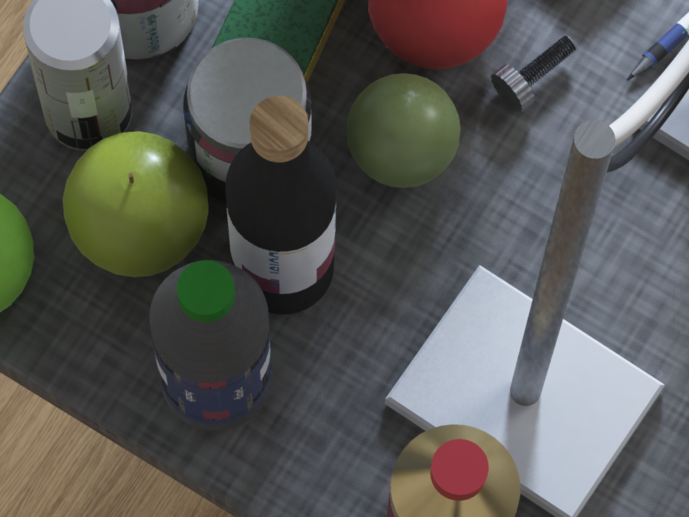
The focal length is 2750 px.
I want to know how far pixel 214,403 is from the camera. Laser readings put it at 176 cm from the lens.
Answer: 176 cm
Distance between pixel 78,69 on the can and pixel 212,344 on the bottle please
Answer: 20 cm
